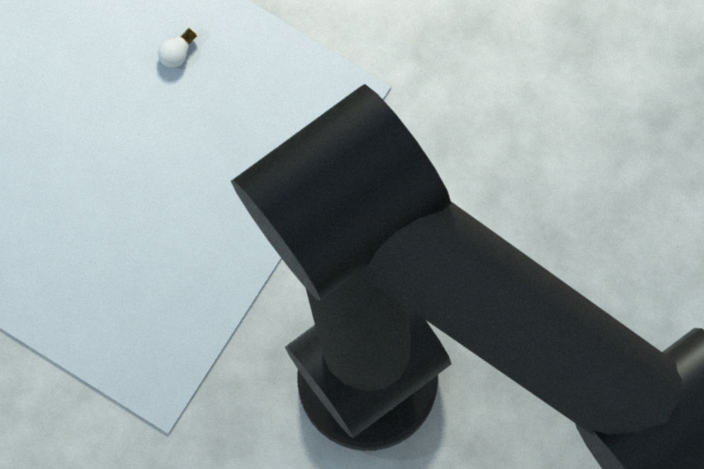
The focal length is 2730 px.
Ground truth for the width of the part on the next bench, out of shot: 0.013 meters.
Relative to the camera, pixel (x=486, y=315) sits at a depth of 1.69 meters.
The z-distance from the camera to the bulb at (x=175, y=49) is 2.41 meters.
